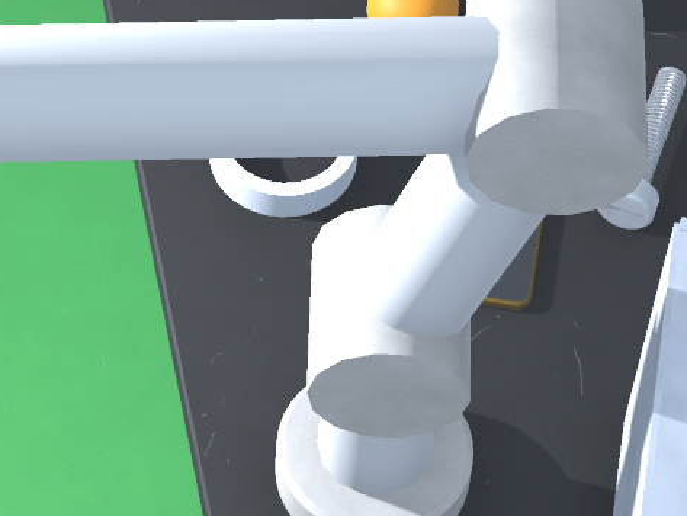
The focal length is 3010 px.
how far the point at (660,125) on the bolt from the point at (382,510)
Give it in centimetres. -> about 35 cm
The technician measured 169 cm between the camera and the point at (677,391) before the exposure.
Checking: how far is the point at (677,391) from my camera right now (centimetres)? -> 169 cm
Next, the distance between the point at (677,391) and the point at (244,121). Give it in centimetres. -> about 32 cm
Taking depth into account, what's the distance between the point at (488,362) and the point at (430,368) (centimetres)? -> about 26 cm
